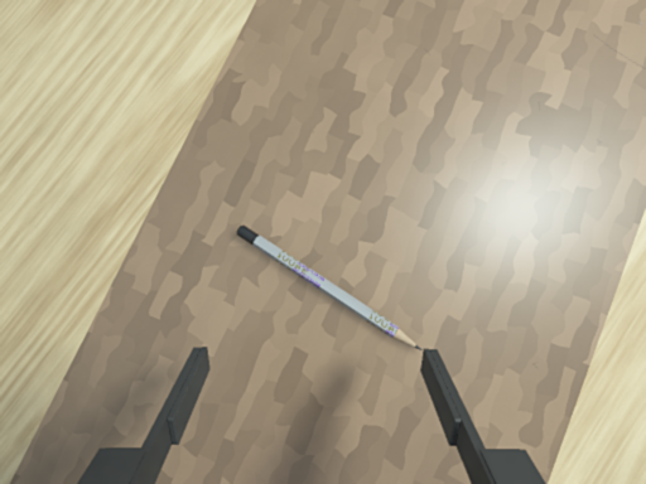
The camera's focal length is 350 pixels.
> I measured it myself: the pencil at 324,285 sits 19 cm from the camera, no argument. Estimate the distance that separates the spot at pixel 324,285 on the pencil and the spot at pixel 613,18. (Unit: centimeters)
23.5 cm
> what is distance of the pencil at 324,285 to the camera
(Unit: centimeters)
19 cm
